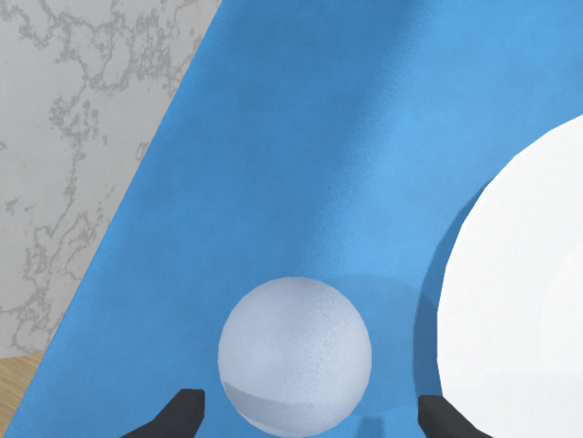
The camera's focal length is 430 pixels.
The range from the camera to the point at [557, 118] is 236 millimeters.
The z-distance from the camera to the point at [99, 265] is 244 millimeters.
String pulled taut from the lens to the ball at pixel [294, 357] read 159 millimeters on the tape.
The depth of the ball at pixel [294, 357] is 159 millimeters.
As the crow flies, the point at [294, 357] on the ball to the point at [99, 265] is 140 millimeters.
